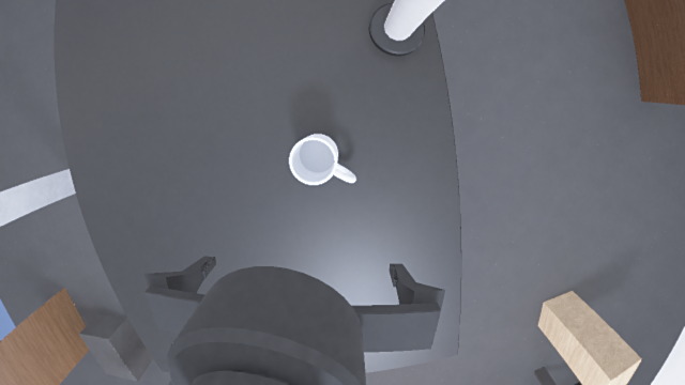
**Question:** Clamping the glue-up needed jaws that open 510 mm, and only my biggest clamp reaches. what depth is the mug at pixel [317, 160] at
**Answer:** 475 mm

